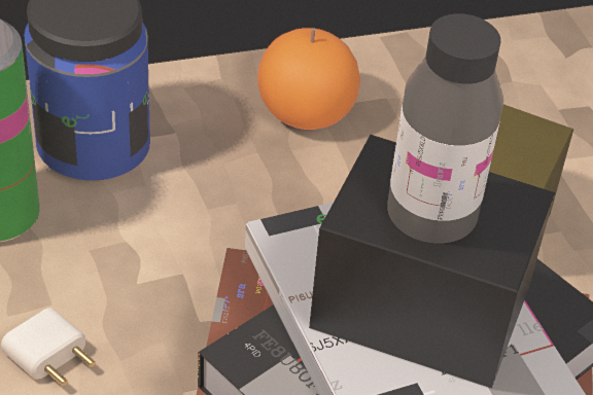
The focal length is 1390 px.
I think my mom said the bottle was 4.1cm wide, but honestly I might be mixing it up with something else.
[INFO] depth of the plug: 75.7cm.
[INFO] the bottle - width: 4.2cm.
